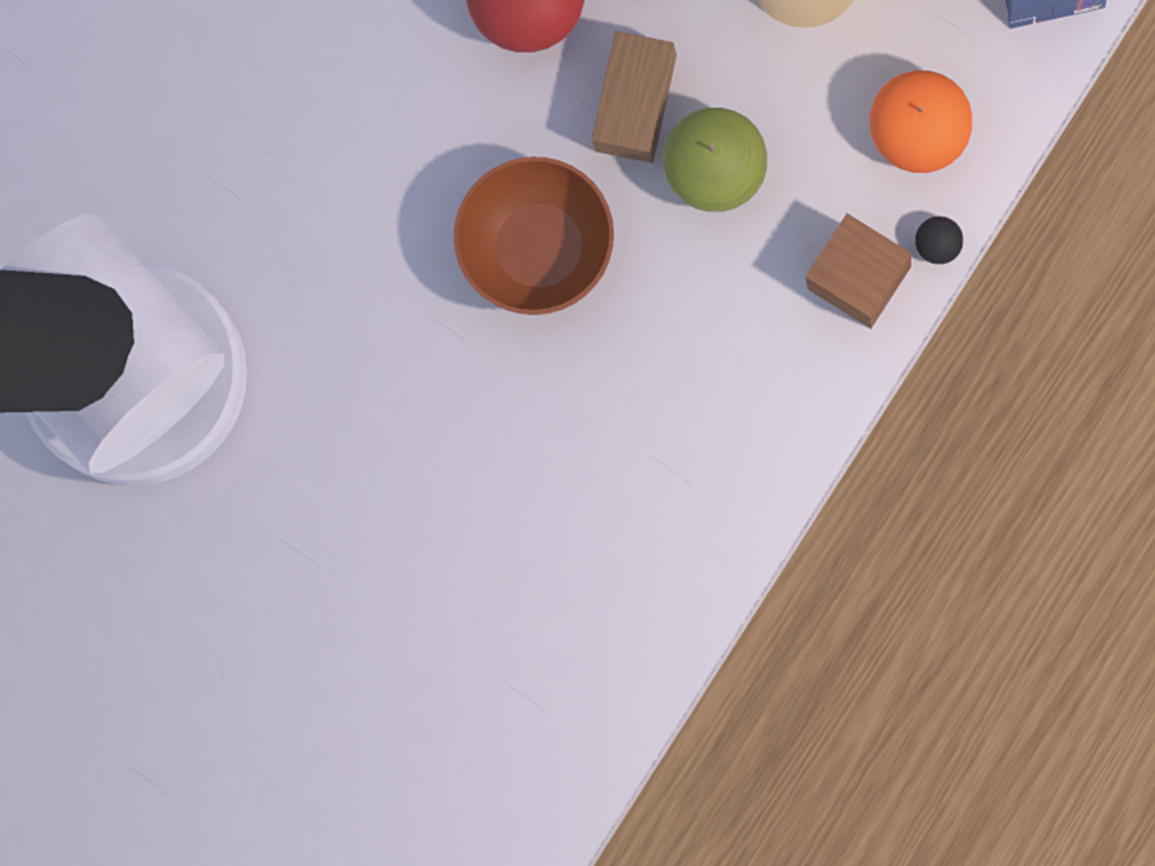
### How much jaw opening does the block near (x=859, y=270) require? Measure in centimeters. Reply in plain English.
About 5 cm across.

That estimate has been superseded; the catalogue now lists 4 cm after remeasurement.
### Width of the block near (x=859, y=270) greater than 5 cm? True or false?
false

